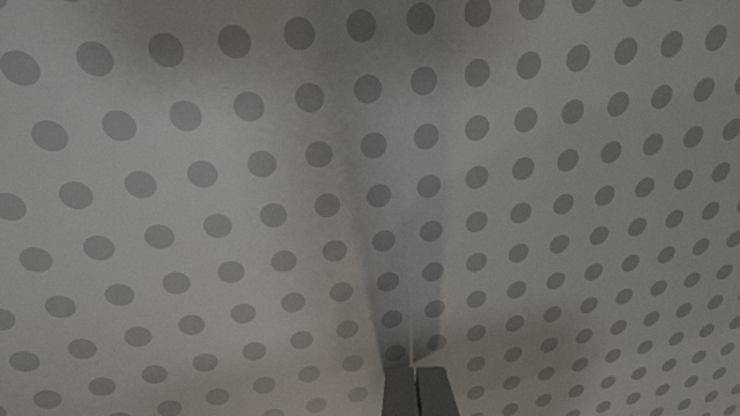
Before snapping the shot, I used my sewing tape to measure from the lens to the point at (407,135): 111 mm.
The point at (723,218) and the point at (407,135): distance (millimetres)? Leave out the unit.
121
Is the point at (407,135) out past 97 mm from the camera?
Yes
